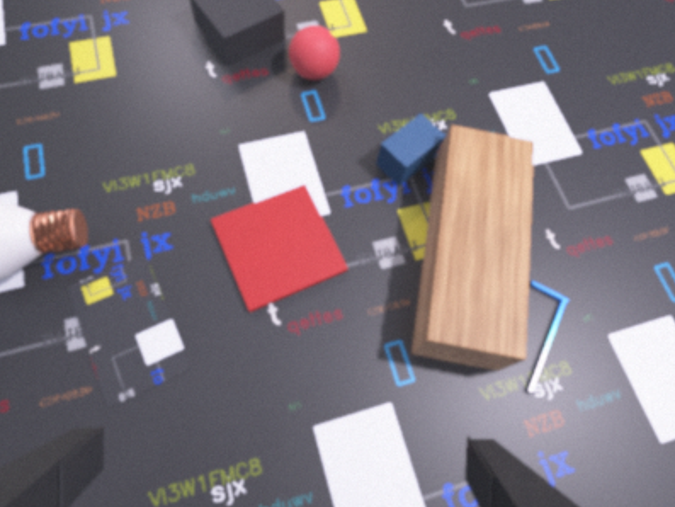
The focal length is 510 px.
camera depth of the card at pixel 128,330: 328 millimetres
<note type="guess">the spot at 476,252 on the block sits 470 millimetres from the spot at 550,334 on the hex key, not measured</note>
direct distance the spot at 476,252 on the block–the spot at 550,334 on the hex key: 83 millimetres
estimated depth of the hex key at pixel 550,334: 344 millimetres
